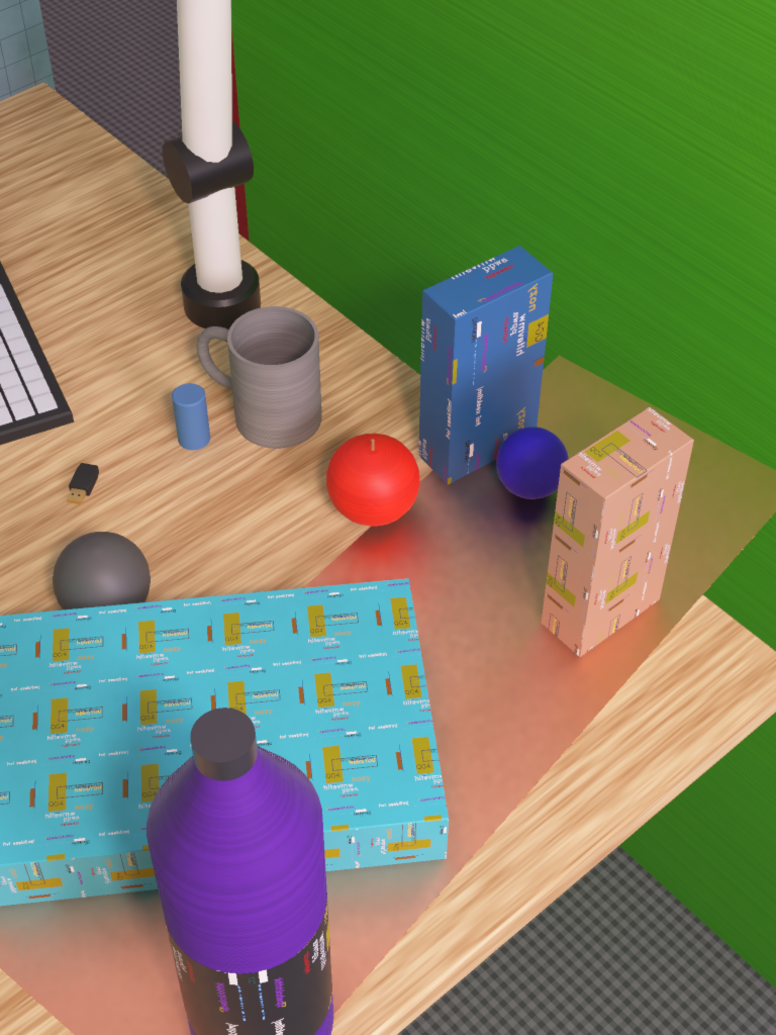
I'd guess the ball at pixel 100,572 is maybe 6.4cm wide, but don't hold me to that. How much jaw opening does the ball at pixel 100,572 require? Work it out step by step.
Distance ≈ 111.7 cm
Endpoints: (53, 573), (148, 564)
Size in the image = sqrt((148 - 53)^2 + (573 - 564)^2) = 95 px
Focal length ≈ 1550 px
True size = distance * size in the image / focal length = 111.7 * 95 / 1550 = 6.8 cm
